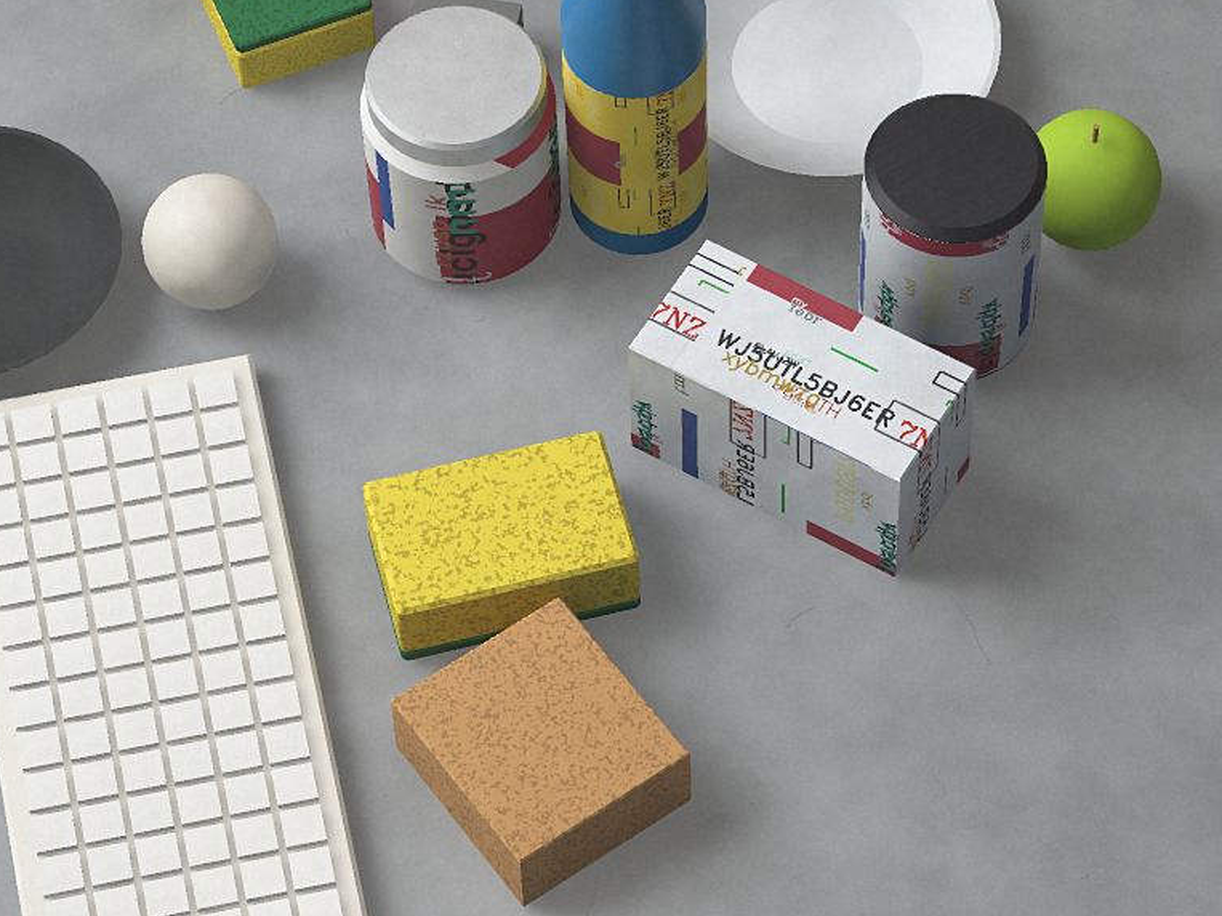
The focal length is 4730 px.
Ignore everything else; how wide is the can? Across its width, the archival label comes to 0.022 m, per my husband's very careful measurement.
0.07 m.
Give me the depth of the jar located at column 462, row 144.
1.92 m.
